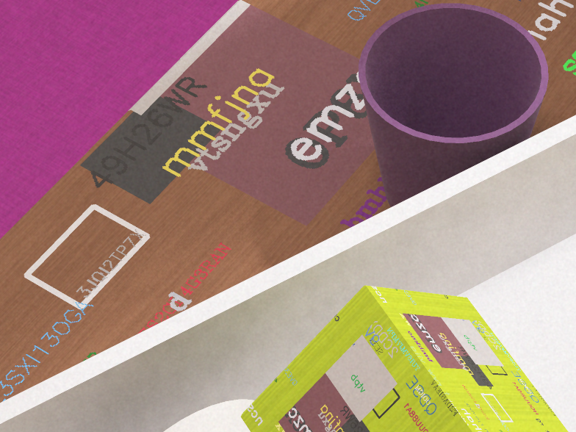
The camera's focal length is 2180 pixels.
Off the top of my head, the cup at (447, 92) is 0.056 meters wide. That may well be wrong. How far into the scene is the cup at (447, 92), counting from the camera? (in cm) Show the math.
Real span ≈ 8.2 cm
Edge pixels: (370, 123), (535, 40)
Apparent span = √((535 - 370)² + (123 - 40)²) = 185 px
Depth = focal length · real span / apparent span = 2180 · 8.2 / 185 = 96.6 cm
